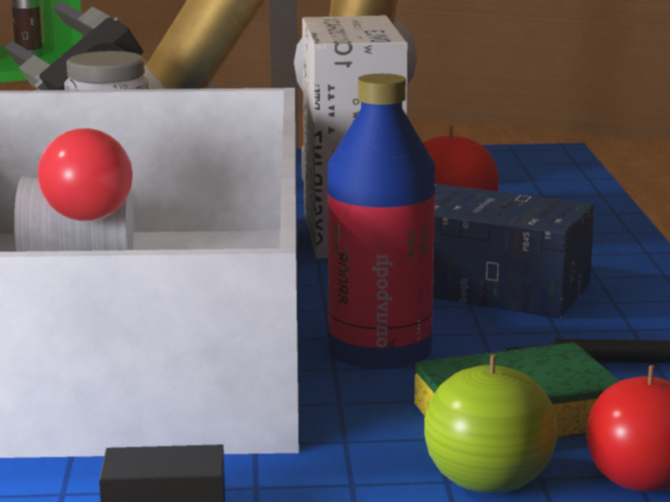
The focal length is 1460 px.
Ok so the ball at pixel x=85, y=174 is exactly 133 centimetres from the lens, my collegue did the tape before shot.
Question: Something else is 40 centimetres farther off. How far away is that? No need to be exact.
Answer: 173 centimetres

